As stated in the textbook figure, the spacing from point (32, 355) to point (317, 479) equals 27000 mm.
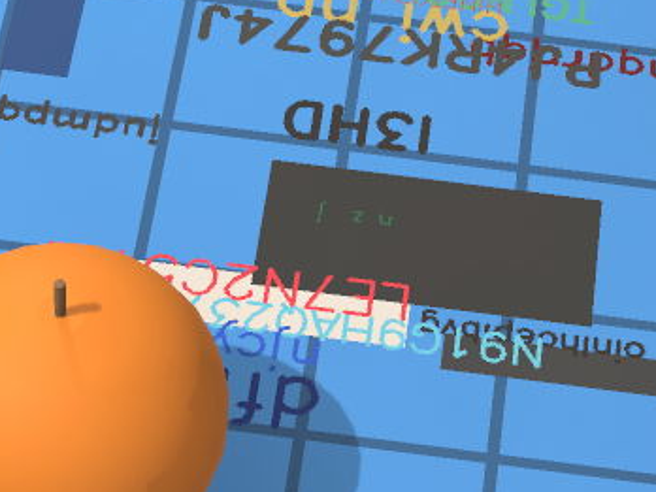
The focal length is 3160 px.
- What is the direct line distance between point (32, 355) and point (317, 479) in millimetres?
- About 94 mm, going by the photo. Is 27000 mm a typo?
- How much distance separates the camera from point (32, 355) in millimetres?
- Around 671 mm.
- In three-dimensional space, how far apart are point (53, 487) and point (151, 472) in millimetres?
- Around 22 mm.
